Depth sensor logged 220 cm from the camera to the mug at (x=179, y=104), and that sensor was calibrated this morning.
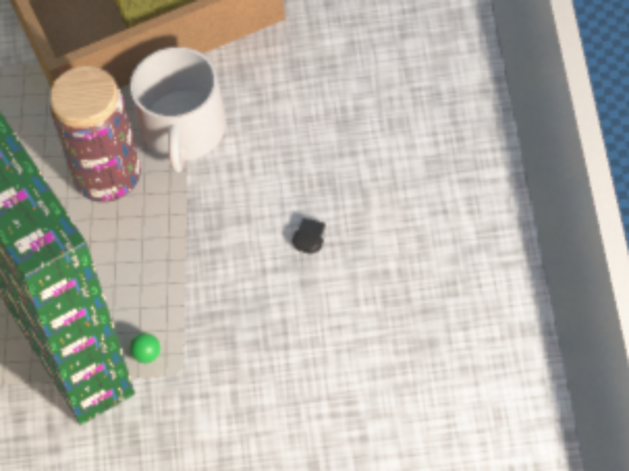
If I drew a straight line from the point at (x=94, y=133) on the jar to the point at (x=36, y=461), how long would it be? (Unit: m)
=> 0.3 m.
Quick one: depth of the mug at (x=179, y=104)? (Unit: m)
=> 2.2 m.
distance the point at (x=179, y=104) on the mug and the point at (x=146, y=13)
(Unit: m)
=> 0.1 m.
